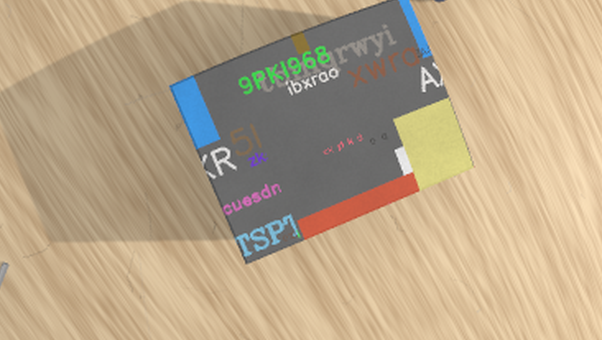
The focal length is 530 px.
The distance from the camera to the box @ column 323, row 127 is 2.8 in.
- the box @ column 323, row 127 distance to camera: 2.8 in
